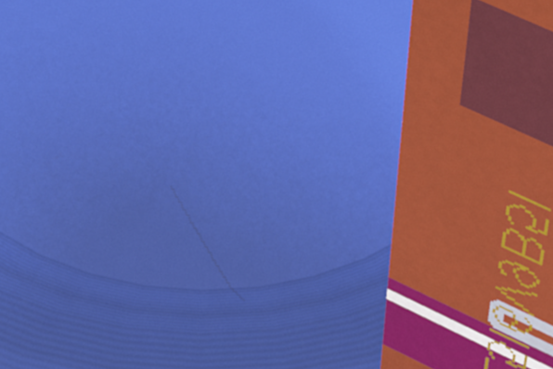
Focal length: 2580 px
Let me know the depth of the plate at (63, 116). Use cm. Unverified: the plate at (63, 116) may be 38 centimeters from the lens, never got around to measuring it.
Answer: 42.4 centimeters
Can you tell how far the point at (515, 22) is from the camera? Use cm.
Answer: 18.7 centimeters
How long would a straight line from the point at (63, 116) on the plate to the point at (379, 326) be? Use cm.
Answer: 7.1 centimeters
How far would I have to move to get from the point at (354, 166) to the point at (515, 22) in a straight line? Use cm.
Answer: 23 centimeters
